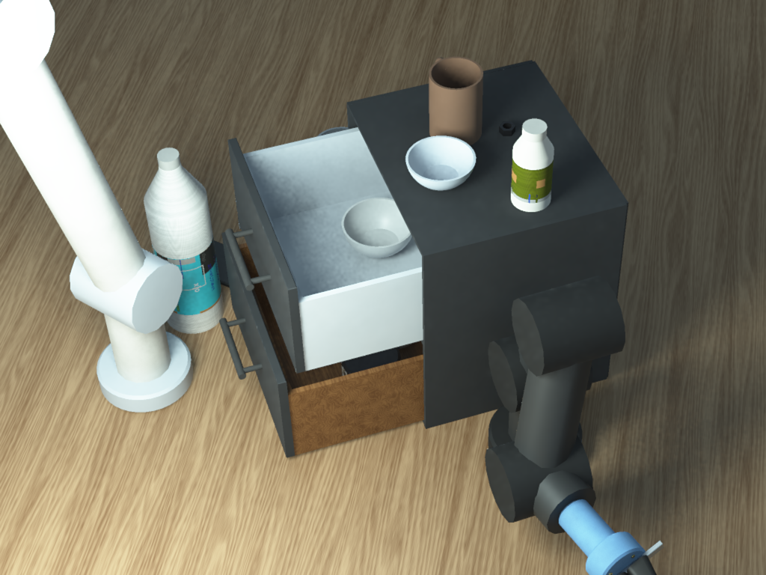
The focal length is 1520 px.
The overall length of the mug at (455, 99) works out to 0.11 metres.
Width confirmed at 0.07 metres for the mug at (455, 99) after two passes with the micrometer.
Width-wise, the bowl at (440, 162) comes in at 0.09 metres.
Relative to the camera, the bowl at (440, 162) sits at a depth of 2.04 metres.
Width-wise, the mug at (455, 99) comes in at 0.07 metres.
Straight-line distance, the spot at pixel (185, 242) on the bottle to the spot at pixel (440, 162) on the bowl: 0.4 metres.
